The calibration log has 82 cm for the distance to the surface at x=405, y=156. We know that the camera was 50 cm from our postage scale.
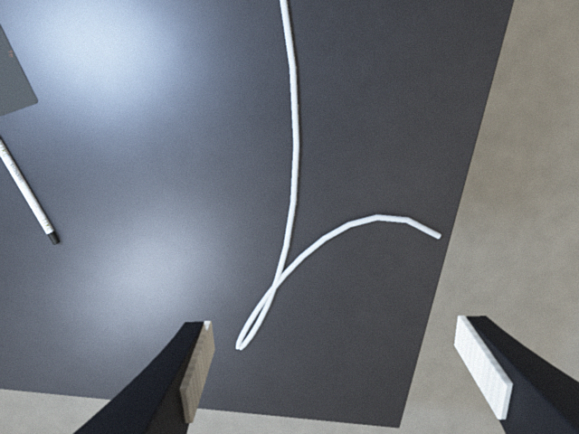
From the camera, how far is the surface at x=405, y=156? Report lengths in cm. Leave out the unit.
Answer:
82
